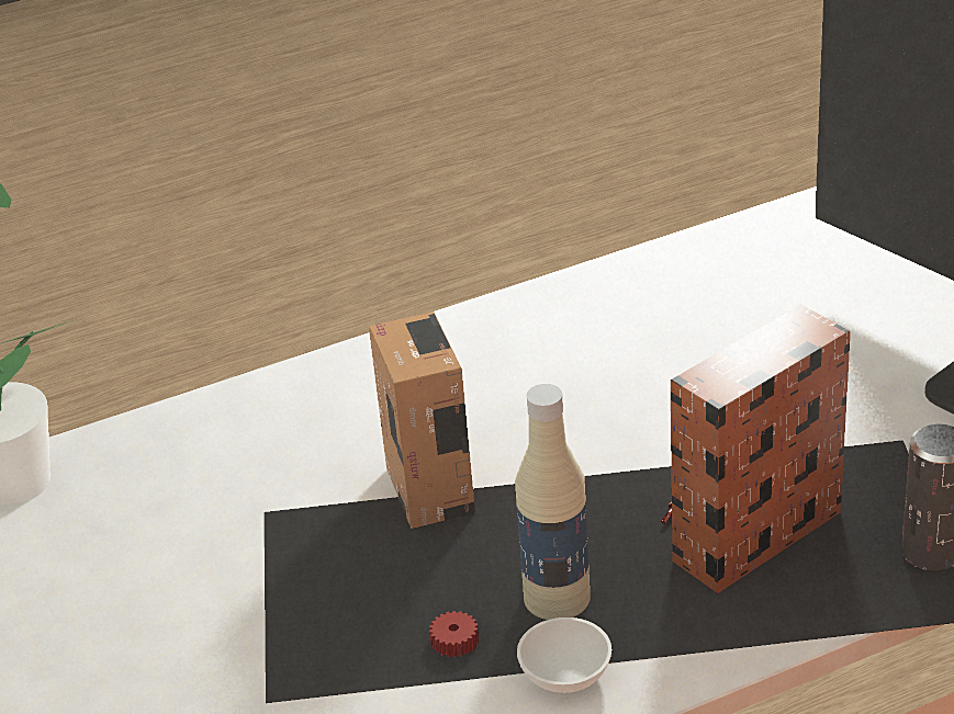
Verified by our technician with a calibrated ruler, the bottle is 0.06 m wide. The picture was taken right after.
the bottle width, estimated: 0.06 m.
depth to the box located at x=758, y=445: 1.75 m.
